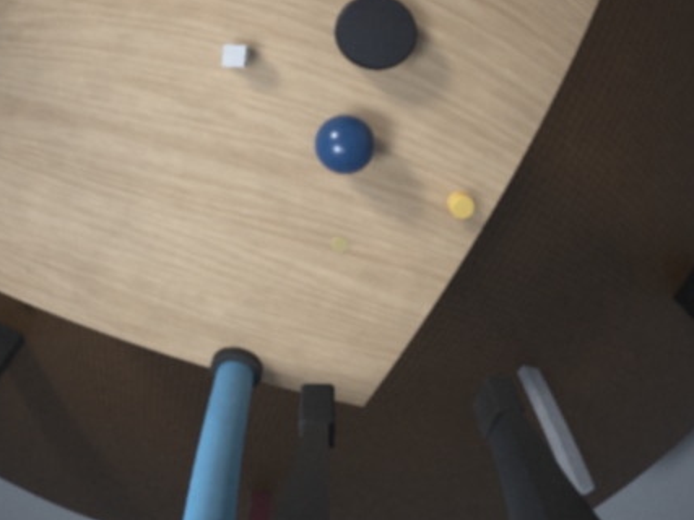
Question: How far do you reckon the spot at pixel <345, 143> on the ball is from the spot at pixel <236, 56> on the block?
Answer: Around 15.3cm.

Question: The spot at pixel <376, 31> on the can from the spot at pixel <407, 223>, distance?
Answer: ~24.3cm

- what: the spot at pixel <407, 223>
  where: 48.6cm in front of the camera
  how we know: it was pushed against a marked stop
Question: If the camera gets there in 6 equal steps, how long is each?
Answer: That comes to 8.1cm.

